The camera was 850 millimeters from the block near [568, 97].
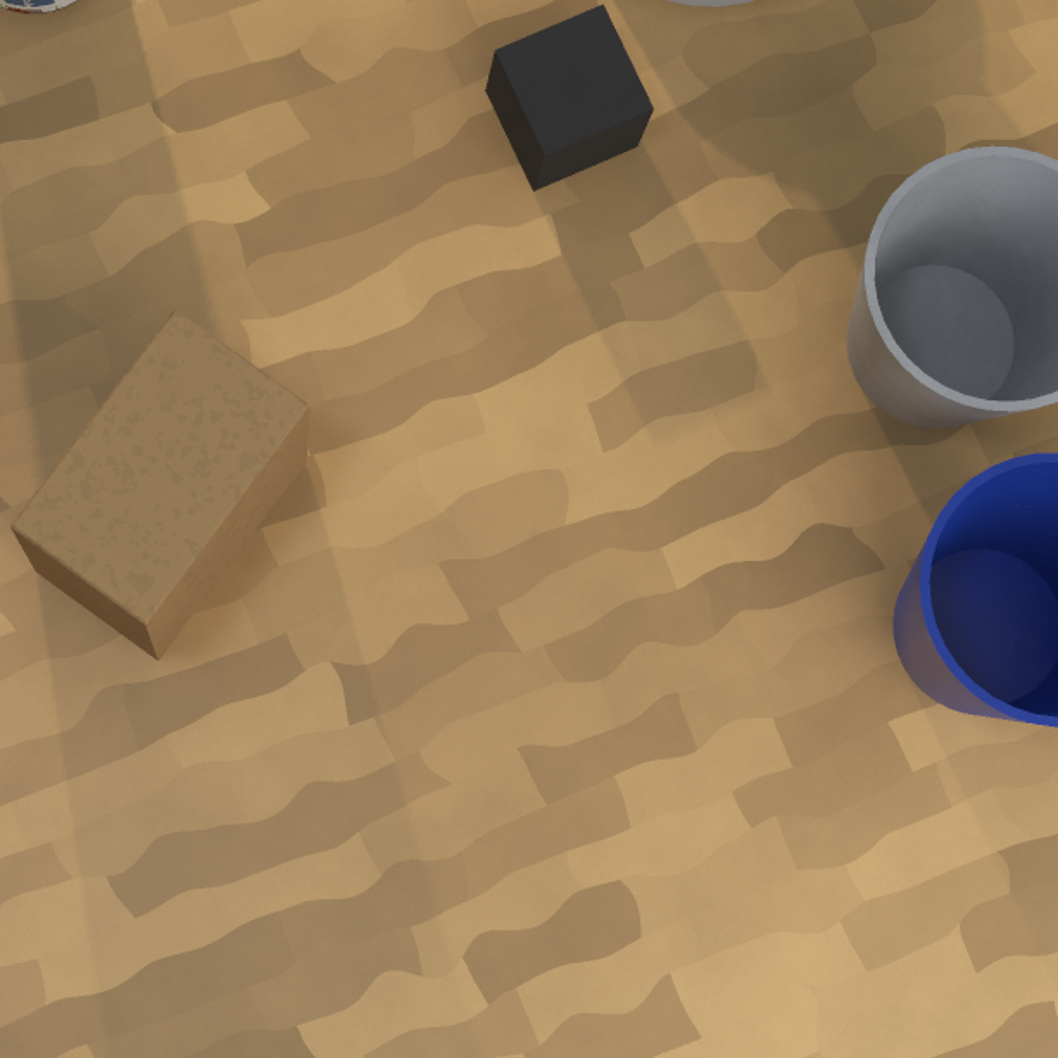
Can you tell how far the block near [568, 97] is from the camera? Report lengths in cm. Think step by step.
Distance from the camera: about 85.0 cm (as stated)
No estimate is needed, so the answer is 85.0 cm.
